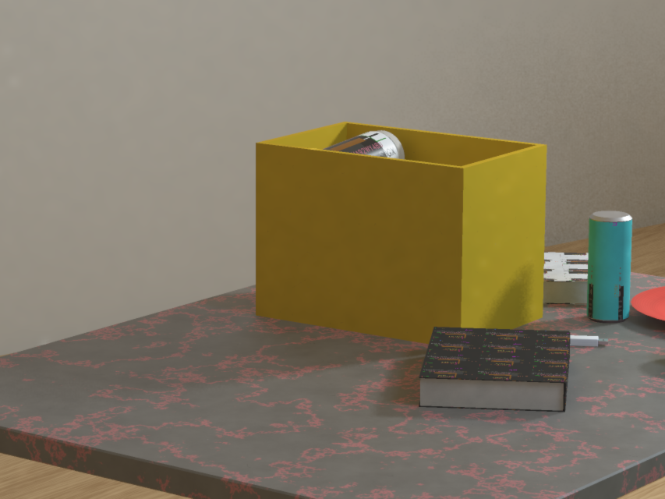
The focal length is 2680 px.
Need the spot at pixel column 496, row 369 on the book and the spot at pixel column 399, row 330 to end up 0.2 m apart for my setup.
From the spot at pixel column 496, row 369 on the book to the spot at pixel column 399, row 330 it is 0.29 m.
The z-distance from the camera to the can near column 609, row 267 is 3.31 m.
